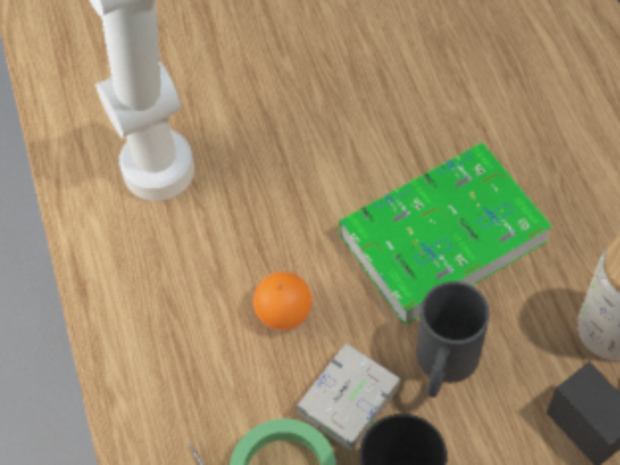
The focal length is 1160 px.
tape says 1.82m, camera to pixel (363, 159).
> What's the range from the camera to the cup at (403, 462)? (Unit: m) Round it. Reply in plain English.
It's 1.57m away.
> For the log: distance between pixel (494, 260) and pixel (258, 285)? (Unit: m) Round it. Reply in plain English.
It comes to 0.34m.
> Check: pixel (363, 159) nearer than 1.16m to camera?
no
